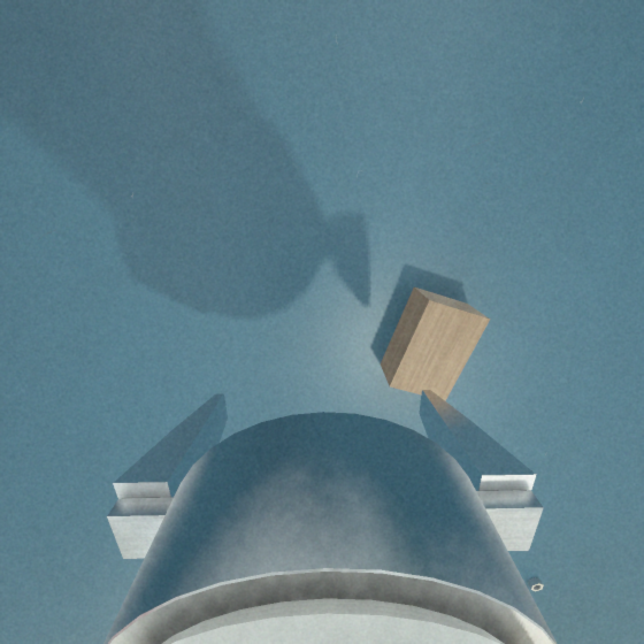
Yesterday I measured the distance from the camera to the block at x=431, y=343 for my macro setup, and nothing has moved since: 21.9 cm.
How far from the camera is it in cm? 21.9 cm.
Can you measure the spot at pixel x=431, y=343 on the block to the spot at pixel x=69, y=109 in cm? 26.9 cm.
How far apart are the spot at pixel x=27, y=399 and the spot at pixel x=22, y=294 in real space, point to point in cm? 9.4 cm.
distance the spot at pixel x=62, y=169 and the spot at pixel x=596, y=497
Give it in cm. 54.8 cm.
